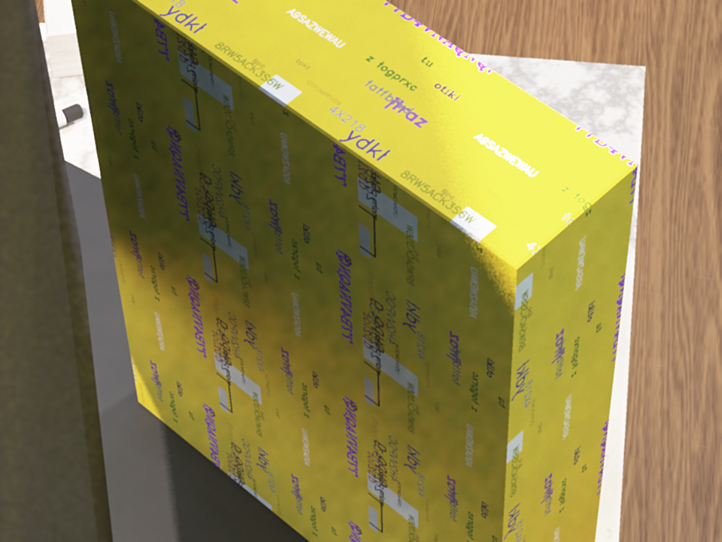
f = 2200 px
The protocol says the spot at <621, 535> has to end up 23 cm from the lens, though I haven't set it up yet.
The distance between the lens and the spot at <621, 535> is 179.3 cm.
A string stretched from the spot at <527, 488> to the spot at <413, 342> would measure 7.4 cm.
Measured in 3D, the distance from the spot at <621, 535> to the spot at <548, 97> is 77.8 cm.
